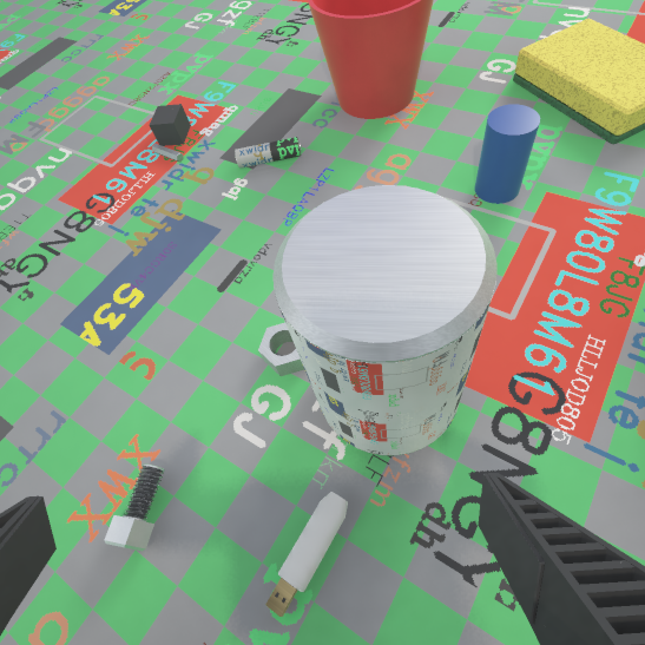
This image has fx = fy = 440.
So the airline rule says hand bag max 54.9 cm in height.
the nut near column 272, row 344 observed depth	25.4 cm
